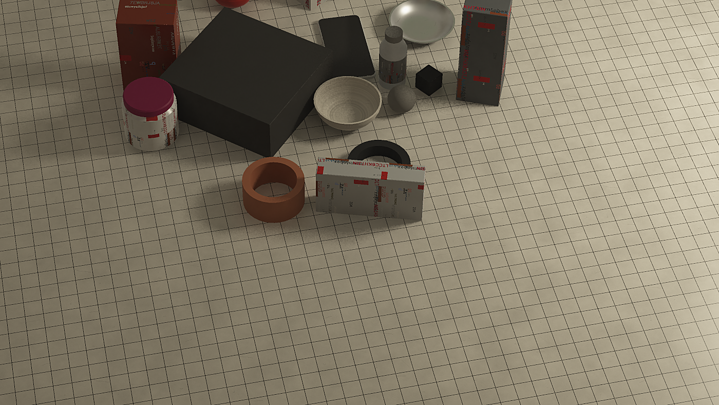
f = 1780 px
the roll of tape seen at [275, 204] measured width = 10 centimetres
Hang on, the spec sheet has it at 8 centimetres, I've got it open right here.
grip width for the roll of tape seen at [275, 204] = 8 centimetres
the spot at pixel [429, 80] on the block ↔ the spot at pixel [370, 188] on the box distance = 25 centimetres
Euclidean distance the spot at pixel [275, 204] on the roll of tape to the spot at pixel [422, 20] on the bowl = 44 centimetres
